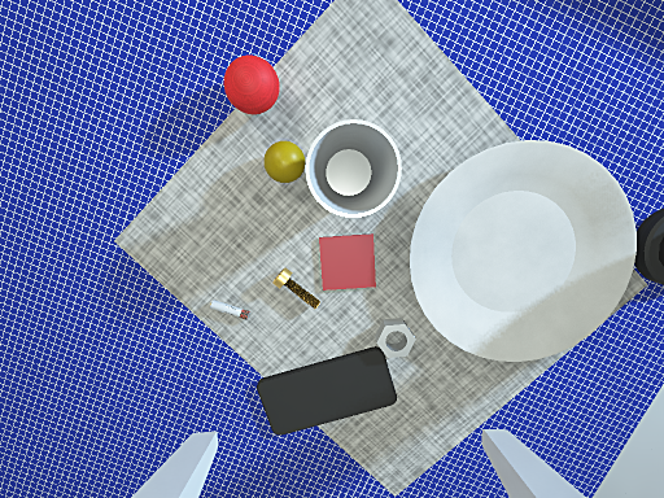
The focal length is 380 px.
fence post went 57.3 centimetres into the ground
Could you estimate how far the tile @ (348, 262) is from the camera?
43 centimetres
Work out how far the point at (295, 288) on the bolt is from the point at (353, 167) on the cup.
14.7 centimetres
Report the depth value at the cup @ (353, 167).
41.2 centimetres
